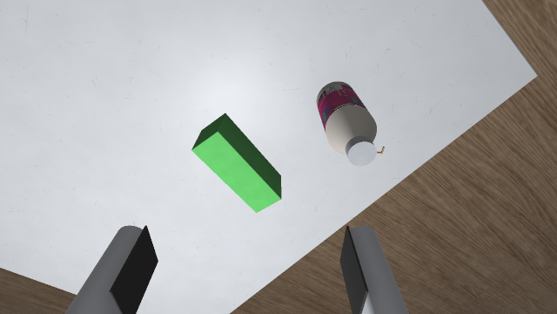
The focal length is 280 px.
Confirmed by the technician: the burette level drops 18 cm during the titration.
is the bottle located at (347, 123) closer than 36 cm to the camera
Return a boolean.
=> true
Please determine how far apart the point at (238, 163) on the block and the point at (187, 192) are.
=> It comes to 17 cm.
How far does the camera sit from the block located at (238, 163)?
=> 41 cm or so.
